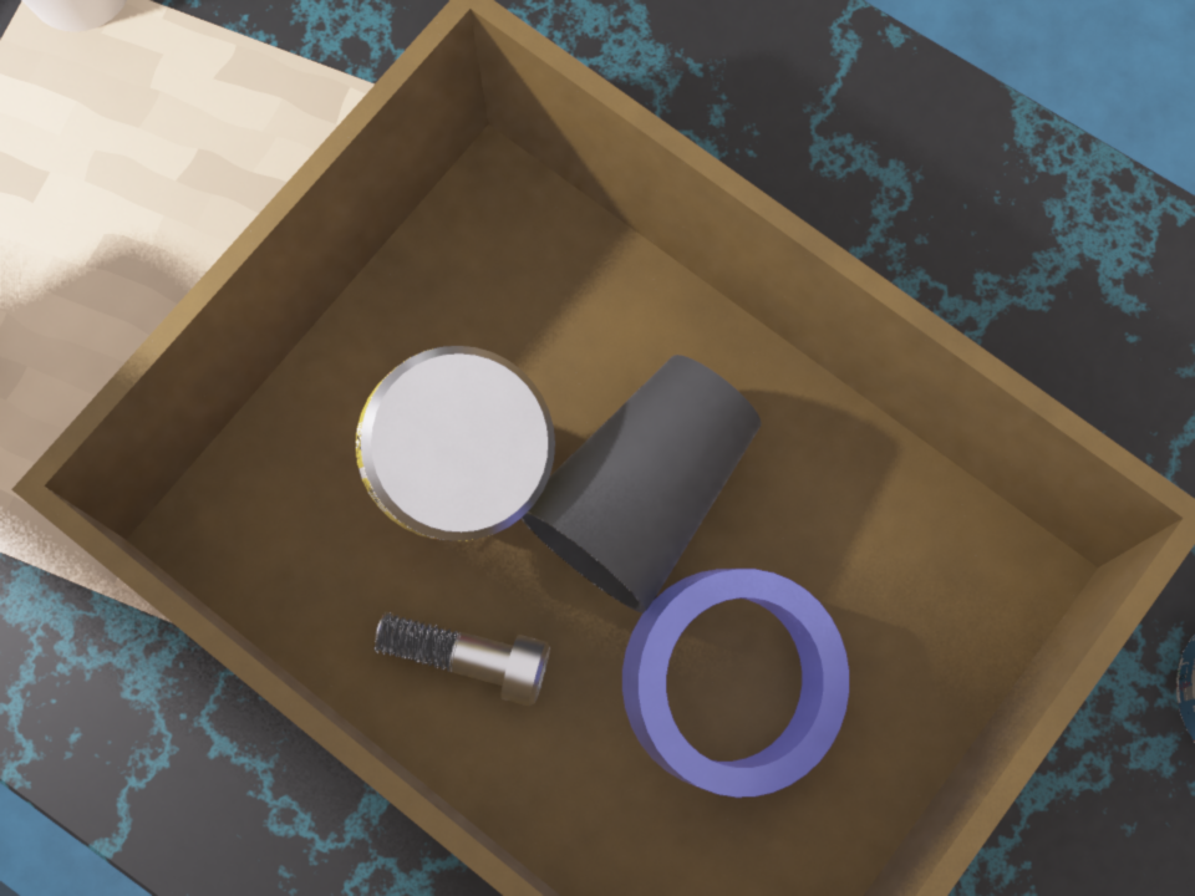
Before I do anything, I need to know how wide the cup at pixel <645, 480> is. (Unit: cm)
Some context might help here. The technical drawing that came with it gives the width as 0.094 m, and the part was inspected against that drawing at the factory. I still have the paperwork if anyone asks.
9.4 cm
